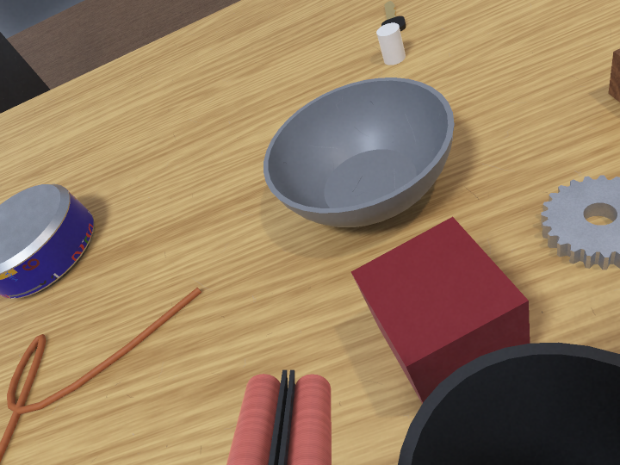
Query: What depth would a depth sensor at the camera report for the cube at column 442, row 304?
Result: The camera is 17.4 centimetres from the cube at column 442, row 304.
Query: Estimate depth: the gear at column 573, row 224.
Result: Maybe 21.9 centimetres.
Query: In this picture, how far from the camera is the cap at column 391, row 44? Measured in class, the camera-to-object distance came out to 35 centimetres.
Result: Depth: 35 centimetres.
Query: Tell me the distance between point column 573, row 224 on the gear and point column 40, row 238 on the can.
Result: I get 31.1 centimetres.
